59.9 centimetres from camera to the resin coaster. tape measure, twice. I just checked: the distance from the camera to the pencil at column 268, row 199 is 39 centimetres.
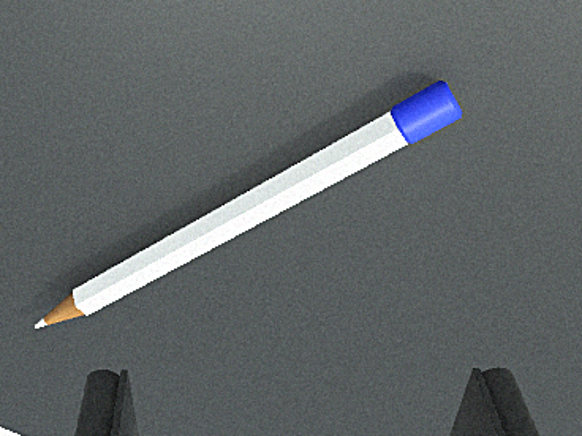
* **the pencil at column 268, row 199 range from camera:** 39 centimetres
